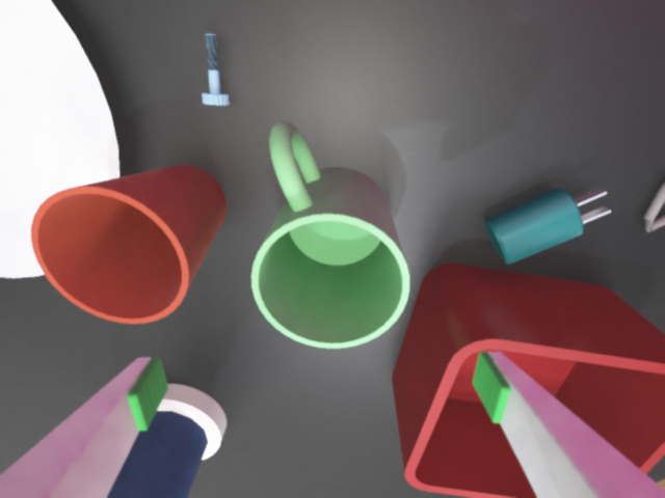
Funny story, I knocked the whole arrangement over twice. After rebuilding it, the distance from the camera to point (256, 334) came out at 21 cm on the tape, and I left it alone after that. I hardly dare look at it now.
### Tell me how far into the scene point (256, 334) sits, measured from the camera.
21 cm.

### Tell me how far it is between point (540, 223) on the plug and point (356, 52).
10.7 cm.

